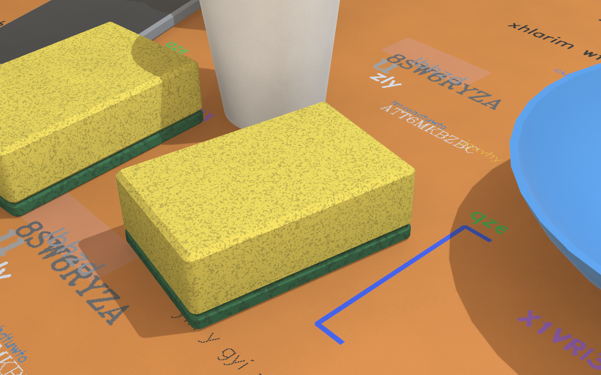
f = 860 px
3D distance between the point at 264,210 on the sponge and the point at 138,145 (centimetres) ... 10.7
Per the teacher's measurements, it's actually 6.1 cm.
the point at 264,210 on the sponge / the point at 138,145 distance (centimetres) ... 6.1
